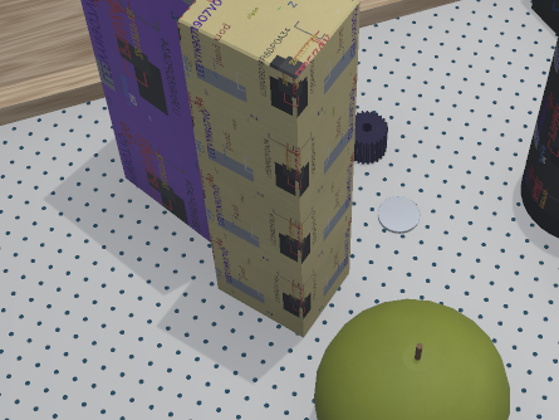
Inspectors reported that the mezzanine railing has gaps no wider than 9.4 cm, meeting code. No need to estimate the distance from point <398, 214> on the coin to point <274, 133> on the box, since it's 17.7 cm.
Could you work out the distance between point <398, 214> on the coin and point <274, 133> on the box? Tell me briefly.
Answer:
From point <398, 214> on the coin to point <274, 133> on the box it is 17.7 cm.
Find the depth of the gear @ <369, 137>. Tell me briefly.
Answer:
The gear @ <369, 137> sits 59.3 cm from the camera.
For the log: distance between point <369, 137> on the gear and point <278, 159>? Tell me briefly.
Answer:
Straight-line distance, point <369, 137> on the gear to point <278, 159>: 16.5 cm.
